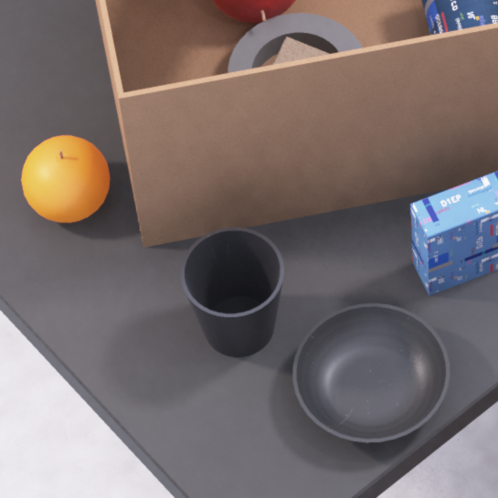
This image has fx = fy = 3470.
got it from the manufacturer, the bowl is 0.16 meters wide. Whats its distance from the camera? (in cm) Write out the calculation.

Real span = 16.0 cm (as stated)
Edges: (292, 372), (449, 372)
Span in the image = 449 - 292 = 157 px
Distance from the camera = focal length * real span / span in the image = 3470 * 16.0 / 157 = 353.6 cm
